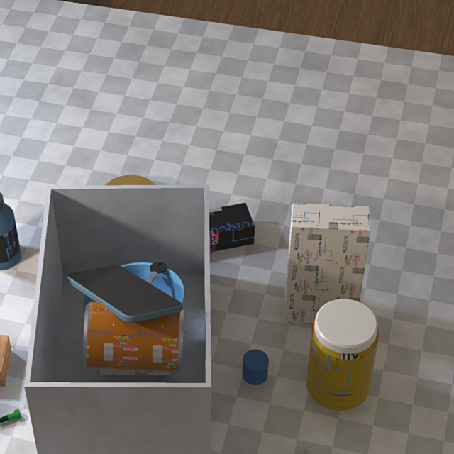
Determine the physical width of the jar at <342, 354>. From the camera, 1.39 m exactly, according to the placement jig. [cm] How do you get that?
Distance = 139.0 cm (given)
Endpoints: (309, 350), (375, 358)
Apparent size = sqrt((375 - 309)**2 + (358 - 350)**2) = 66 px
Focal length ~ 1200 px
True size = distance * apparent size / focal length = 139.0 * 66 / 1200 = 7.6 cm
